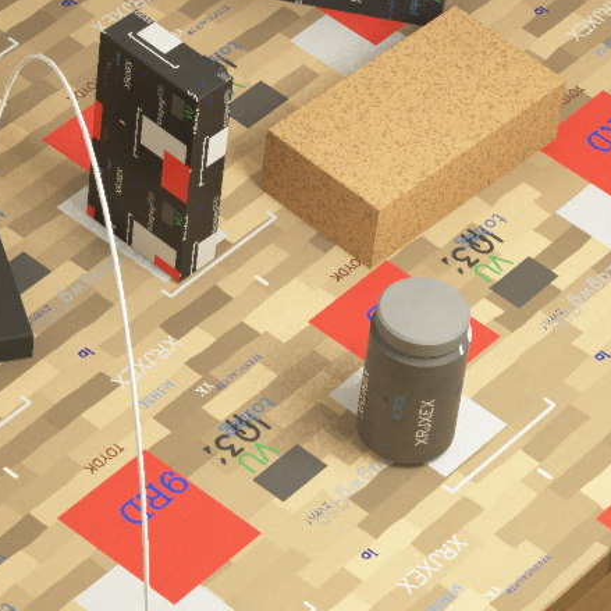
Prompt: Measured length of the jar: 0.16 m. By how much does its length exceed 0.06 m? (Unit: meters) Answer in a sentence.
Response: Going by the figure you gave, it's 0.1 m.

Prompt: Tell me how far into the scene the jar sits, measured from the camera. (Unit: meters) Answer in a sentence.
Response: The camera depth at the jar is 3.26 m.

